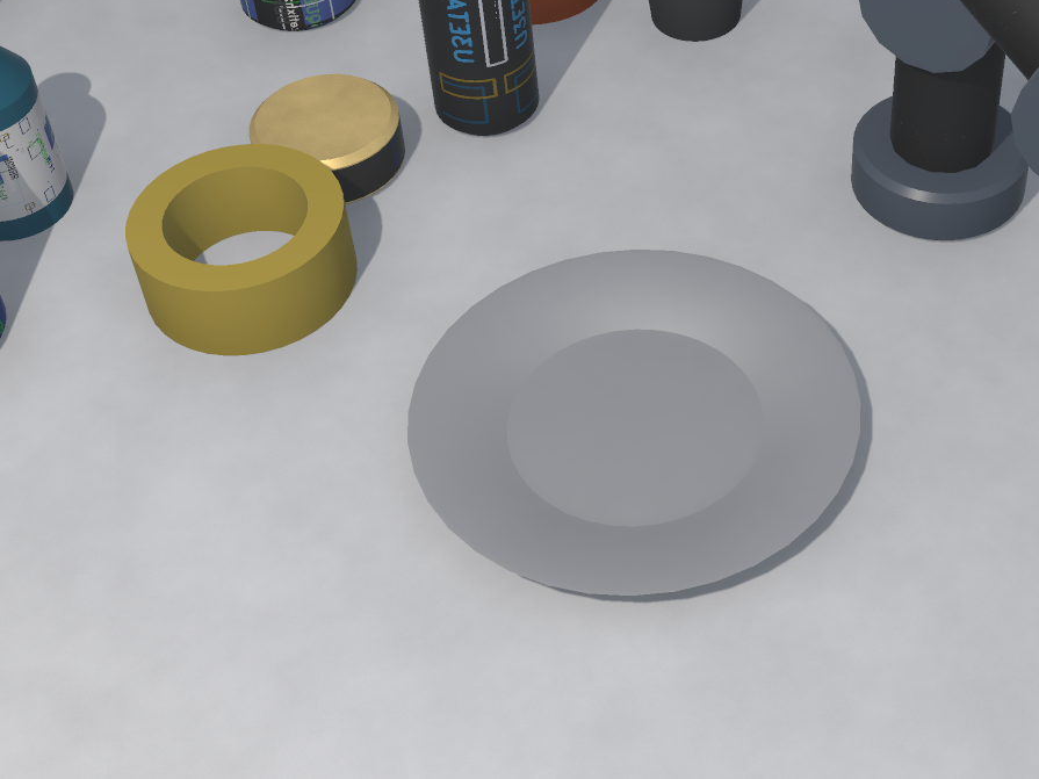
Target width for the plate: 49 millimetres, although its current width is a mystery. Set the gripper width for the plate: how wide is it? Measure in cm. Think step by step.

Depth ≈ 88.5 cm
Opposite edges: (408, 422), (859, 422)
Span in the image = 859 - 408 = 451 px
Focal length ≈ 1800 px
Physical span = depth * span in the image / focal length = 88.5 * 451 / 1800 = 22.2 cm
